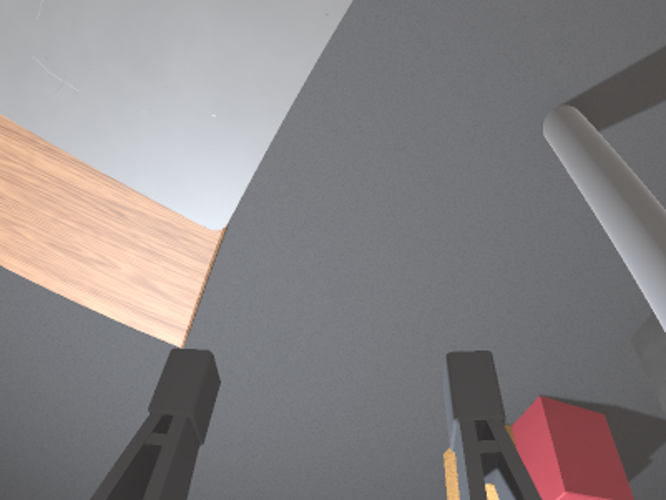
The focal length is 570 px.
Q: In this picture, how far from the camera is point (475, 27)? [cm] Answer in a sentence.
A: The distance between the lens and point (475, 27) is 97.7 cm.
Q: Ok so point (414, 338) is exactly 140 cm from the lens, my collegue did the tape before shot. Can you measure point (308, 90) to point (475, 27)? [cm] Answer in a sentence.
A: Going straight from point (308, 90) to point (475, 27) covers 34.4 cm.
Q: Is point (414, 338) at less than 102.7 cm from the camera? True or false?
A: false
